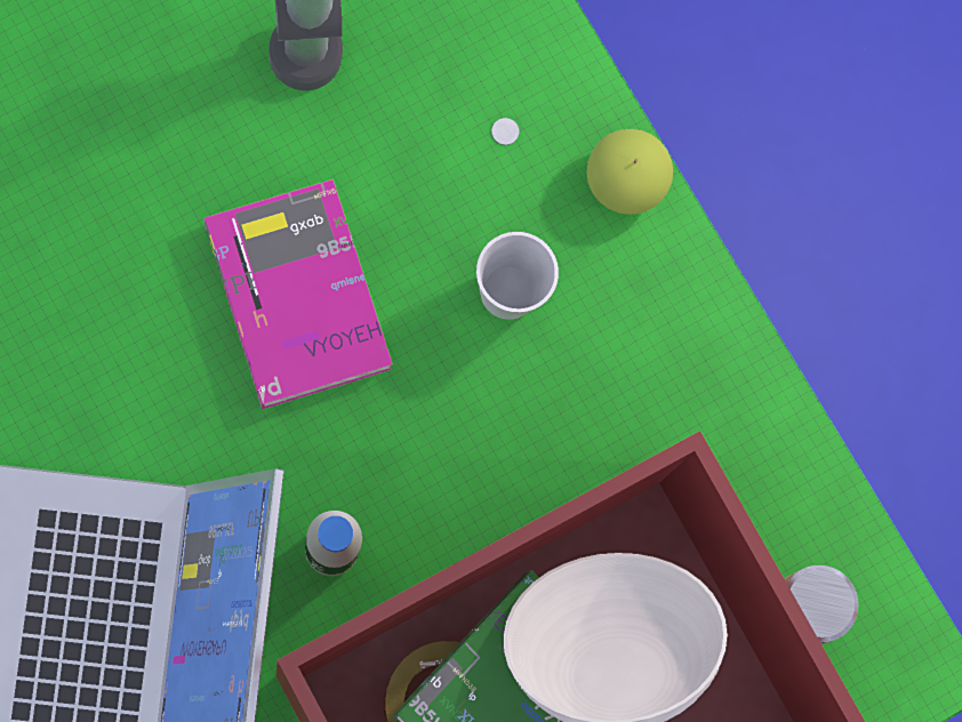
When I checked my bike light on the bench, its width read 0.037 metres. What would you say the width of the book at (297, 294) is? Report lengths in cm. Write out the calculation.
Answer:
Depth ≈ 260.0 cm
Endpoints: (233, 313), (362, 273)
Apparent size = √((362 − 233)² + (313 − 273)²) = 135 px
Focal length ≈ 2870 px
Real size = depth × apparent size ÷ focal length = 260.0 × 135 ÷ 2870 = 12.2 cm
